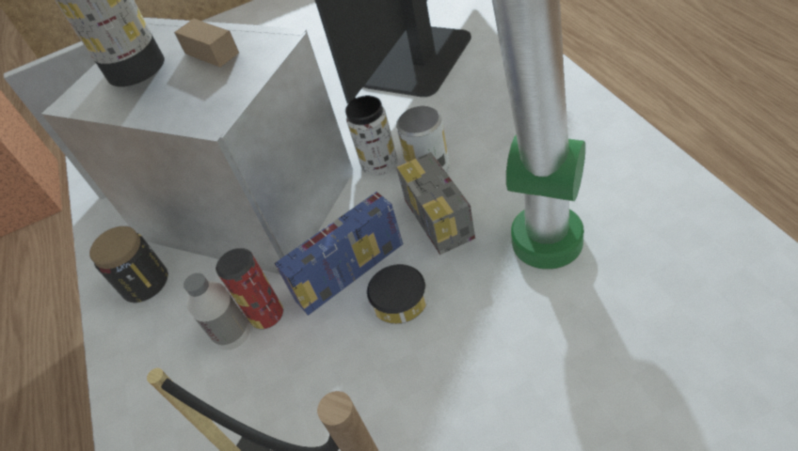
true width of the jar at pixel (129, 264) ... 8 cm.
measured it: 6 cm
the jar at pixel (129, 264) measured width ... 6 cm.
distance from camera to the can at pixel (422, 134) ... 74 cm.
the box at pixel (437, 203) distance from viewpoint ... 69 cm.
